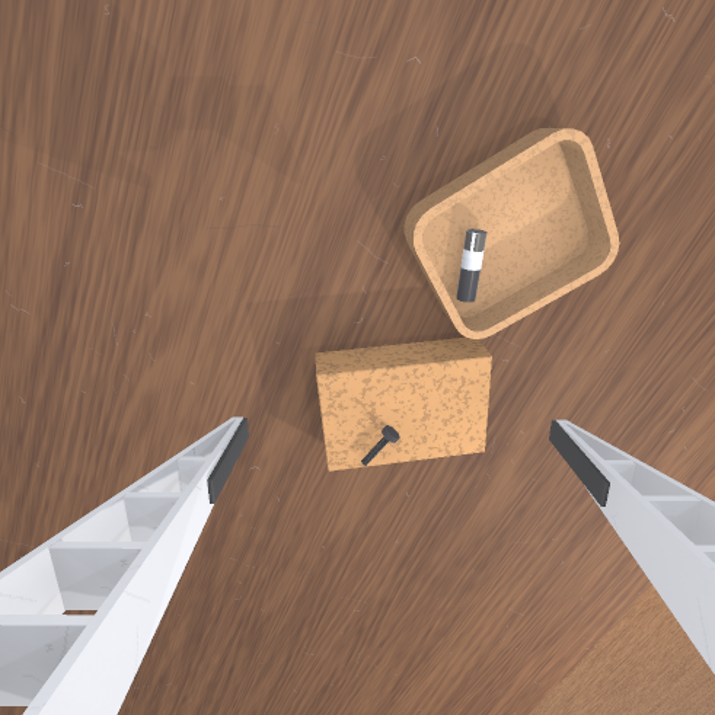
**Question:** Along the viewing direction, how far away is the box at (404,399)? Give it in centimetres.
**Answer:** 35.4 centimeters

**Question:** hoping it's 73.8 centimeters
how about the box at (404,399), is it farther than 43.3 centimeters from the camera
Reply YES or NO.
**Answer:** NO

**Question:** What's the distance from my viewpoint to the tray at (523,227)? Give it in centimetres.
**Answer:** 34.2 centimeters

